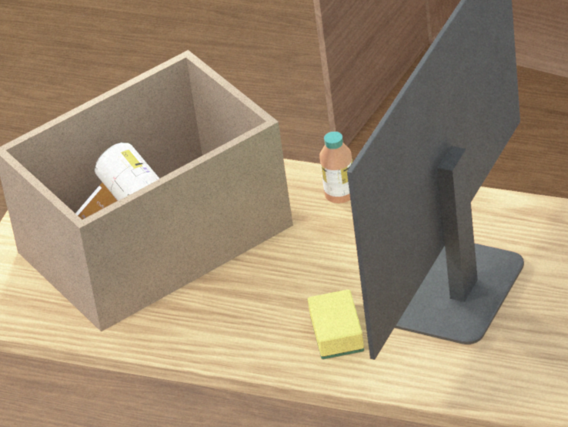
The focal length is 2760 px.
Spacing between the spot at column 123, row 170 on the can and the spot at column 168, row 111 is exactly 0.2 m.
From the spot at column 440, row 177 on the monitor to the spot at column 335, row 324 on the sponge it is 0.3 m.
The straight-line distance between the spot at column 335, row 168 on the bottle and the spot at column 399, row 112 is 0.5 m.
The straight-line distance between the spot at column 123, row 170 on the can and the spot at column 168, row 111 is 0.2 m.
